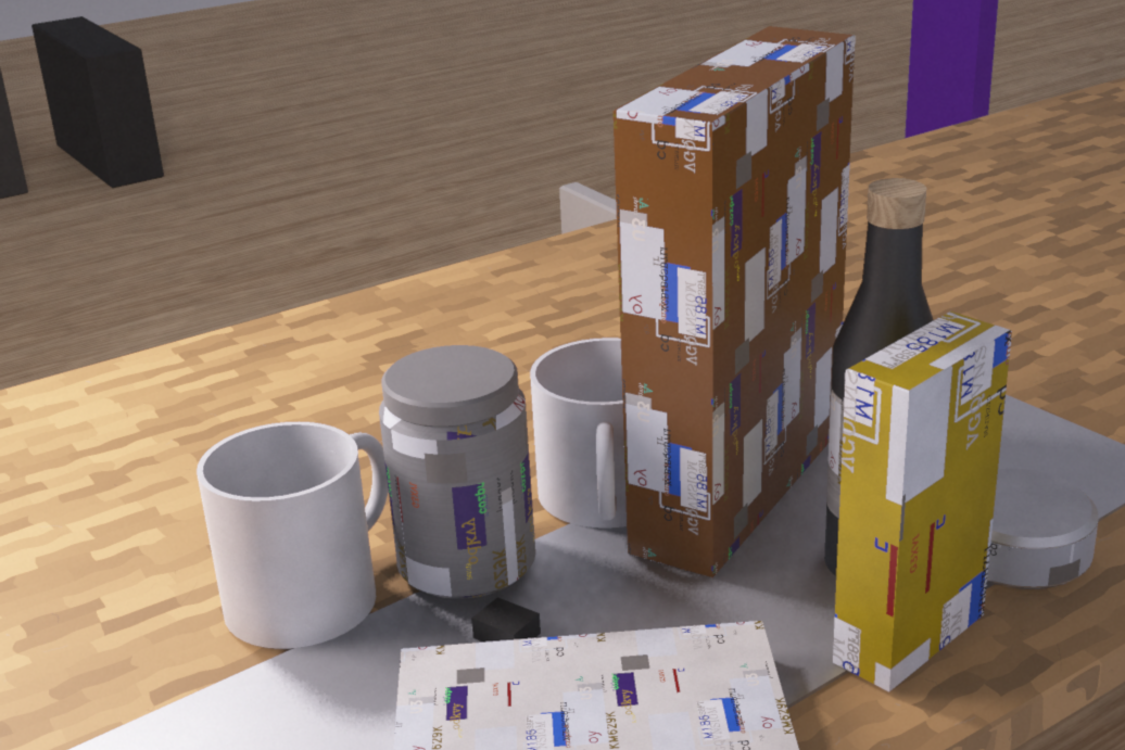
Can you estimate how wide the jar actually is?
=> 79 millimetres
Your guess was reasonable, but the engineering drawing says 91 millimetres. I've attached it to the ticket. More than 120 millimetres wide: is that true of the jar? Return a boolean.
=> False
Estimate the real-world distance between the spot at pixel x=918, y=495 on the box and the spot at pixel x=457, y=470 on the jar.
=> 285 millimetres
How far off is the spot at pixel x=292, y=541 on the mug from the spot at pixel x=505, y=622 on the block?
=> 140 millimetres
